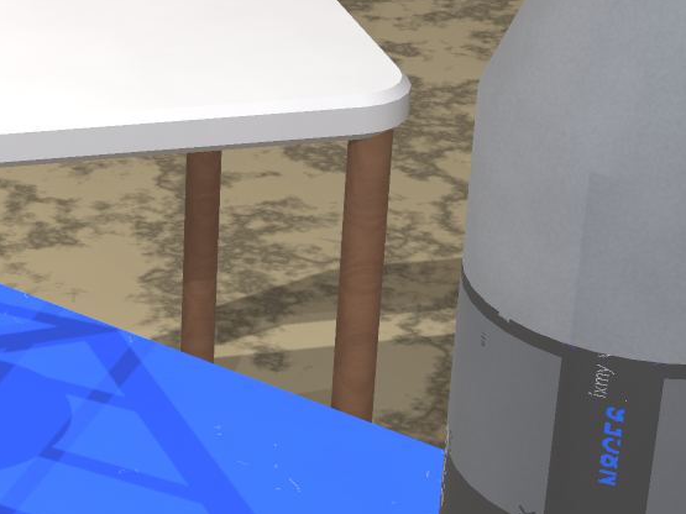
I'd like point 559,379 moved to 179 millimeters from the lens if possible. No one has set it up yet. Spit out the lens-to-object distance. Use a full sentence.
In camera coordinates, point 559,379 has a depth of 448 millimeters.
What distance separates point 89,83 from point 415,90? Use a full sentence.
A string stretched from point 89,83 to point 415,90 would measure 1288 millimeters.
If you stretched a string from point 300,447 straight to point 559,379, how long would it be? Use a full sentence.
The straight-line distance between point 300,447 and point 559,379 is 261 millimeters.
